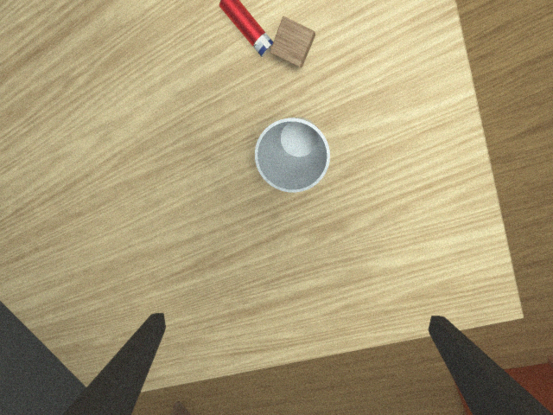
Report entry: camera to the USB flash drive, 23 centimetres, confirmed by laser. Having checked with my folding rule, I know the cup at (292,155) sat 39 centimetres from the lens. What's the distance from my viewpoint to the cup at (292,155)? It's 39 centimetres away.
